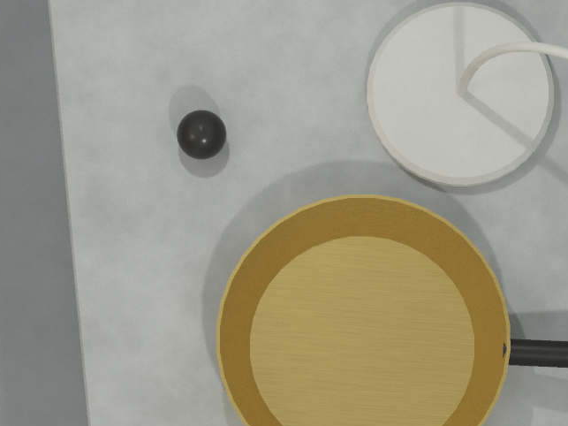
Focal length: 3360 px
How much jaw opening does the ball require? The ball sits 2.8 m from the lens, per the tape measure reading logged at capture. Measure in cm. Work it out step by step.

Distance from the camera = 280.0 cm (your figure)
Opposite edges: (177, 134), (225, 134)
Span in the image = 225 - 177 = 48 px
Real span = distance from the camera * span in the image / focal length = 280.0 * 48 / 3360 = 4.0 cm
